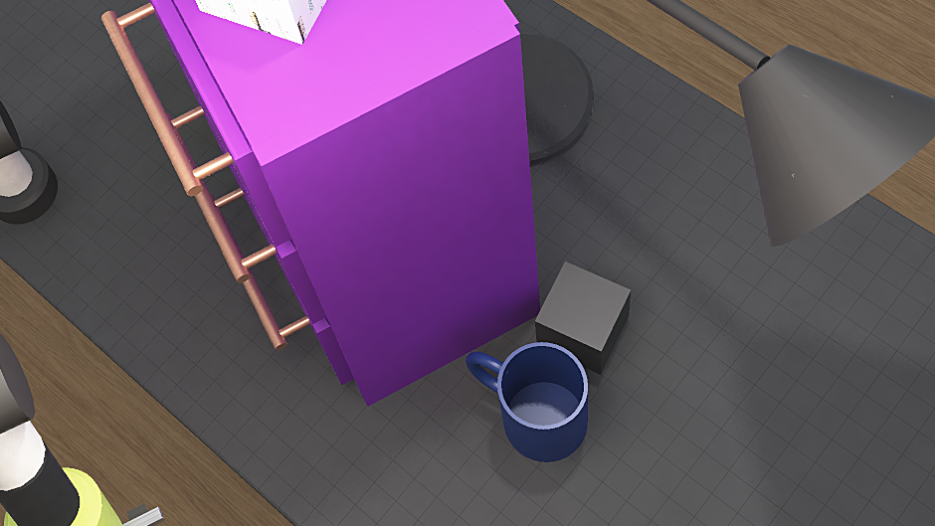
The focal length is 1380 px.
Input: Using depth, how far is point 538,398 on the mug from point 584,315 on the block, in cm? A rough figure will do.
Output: 9 centimeters.
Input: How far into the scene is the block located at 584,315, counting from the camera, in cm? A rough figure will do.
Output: 113 centimeters.
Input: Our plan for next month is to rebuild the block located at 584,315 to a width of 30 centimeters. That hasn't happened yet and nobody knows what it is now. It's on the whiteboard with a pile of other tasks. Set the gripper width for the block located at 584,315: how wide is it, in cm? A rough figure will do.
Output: 6 centimeters.
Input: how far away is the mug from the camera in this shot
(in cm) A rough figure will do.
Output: 115 centimeters.
